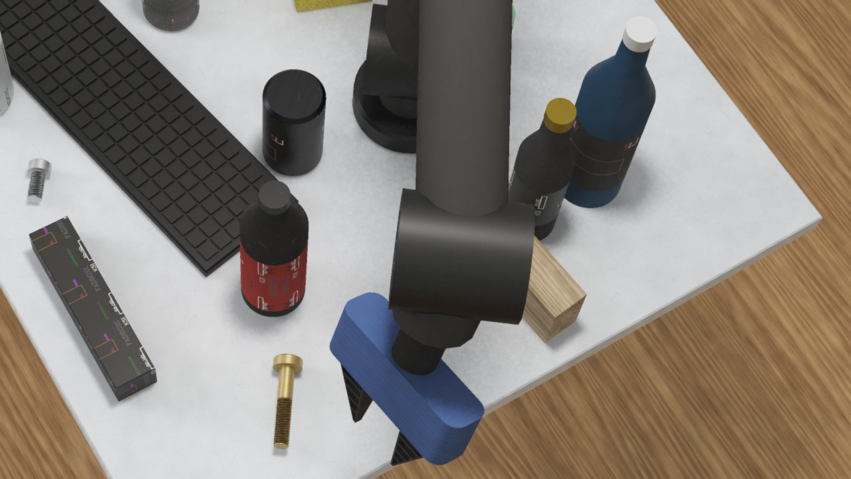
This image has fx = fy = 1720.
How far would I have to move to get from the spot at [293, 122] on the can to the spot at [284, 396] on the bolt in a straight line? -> About 0.28 m.
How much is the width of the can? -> About 0.06 m.
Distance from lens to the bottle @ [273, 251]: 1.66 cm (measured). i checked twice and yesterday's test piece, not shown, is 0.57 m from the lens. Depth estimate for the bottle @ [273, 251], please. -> 1.66 cm can't be right. It looks like about 1.66 m.
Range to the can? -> About 1.77 m.
